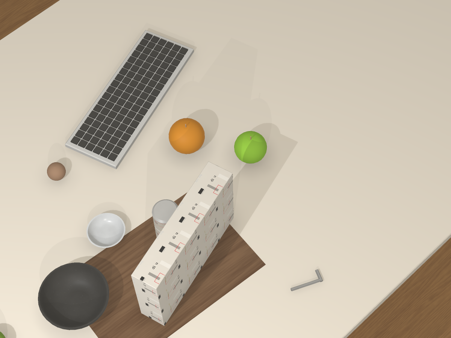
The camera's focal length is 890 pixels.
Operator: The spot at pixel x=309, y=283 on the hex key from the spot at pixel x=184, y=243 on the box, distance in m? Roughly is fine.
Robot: 0.3 m
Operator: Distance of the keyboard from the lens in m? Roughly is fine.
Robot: 2 m
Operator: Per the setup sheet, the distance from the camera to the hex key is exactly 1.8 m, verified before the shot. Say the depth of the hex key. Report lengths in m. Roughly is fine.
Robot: 1.8 m
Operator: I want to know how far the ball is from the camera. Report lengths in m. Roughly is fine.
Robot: 1.9 m
